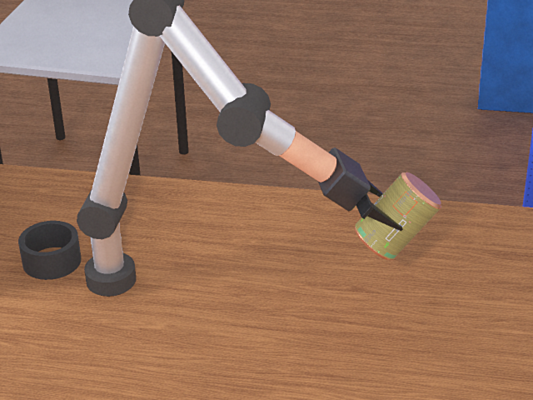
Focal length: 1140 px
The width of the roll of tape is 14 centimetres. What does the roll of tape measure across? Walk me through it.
Physical span ≈ 14.0 cm (as stated)
So the width is 14.0 cm.
